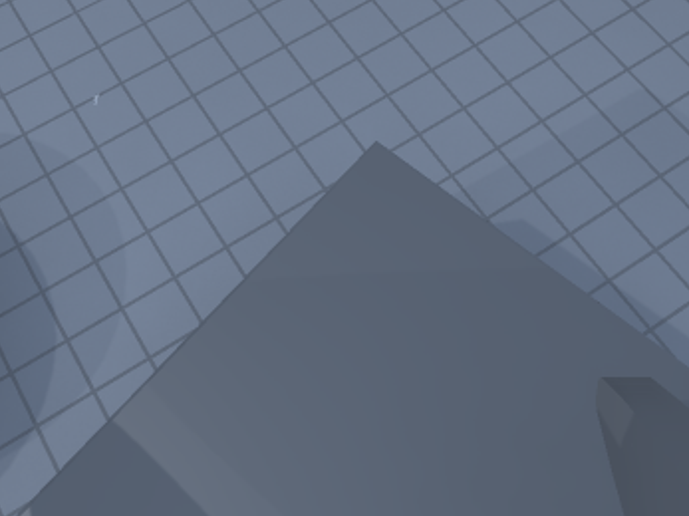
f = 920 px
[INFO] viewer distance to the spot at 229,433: 14.4 centimetres
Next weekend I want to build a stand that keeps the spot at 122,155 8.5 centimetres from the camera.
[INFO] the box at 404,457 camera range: 14.2 centimetres
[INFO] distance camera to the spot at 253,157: 21.5 centimetres
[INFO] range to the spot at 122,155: 21.5 centimetres
